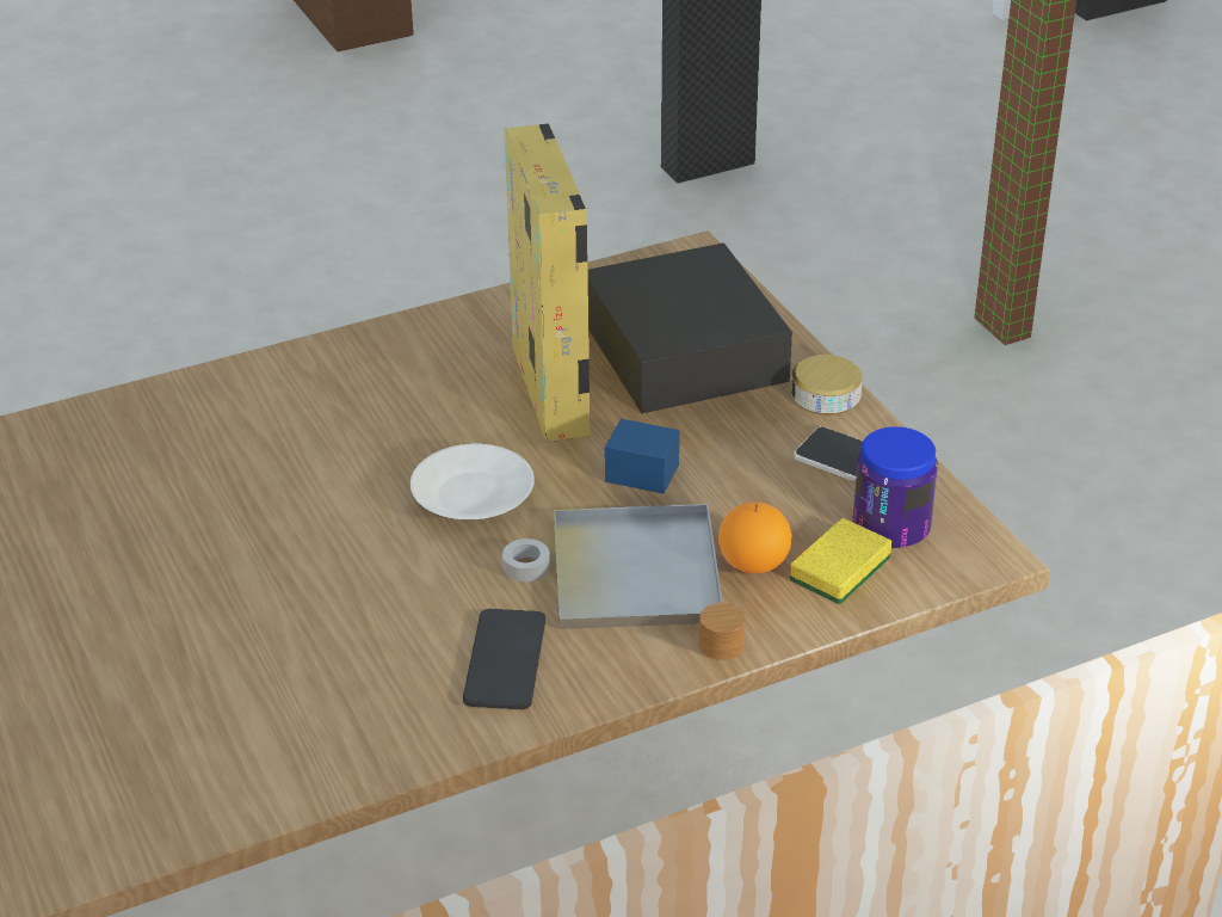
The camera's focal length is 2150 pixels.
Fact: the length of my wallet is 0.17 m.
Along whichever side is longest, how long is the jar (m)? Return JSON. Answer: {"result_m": 0.12}
